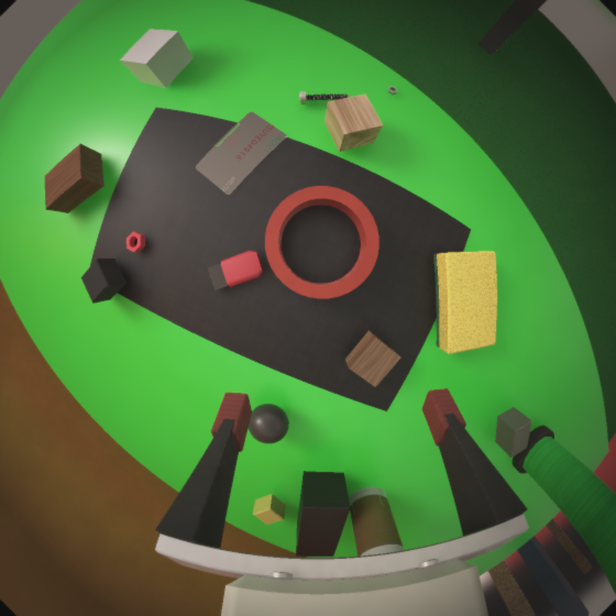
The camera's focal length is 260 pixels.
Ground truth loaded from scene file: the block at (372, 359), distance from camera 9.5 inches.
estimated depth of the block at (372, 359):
9.5 inches
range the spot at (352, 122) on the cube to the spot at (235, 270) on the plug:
7 inches
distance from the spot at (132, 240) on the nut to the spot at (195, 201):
3.4 inches
